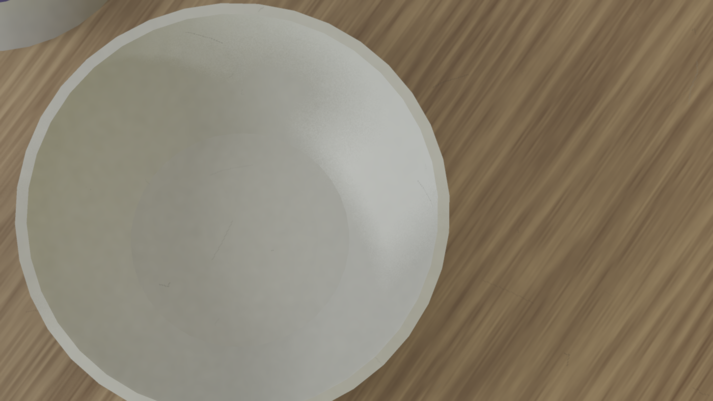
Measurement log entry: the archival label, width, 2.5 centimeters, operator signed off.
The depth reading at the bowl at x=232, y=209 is 57 centimeters.
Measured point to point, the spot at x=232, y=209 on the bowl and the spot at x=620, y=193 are 11 centimeters apart.
